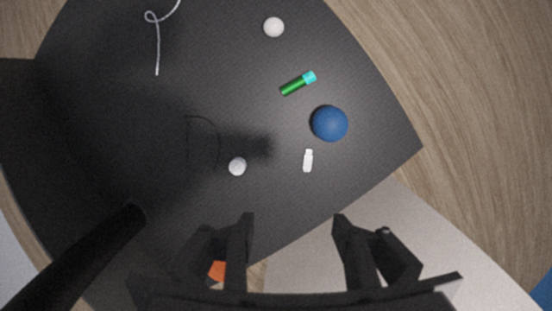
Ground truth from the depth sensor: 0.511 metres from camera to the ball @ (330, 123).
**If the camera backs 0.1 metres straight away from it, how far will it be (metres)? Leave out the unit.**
0.611

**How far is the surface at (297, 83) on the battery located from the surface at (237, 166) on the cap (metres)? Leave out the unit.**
0.266

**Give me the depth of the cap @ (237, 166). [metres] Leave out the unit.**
0.607

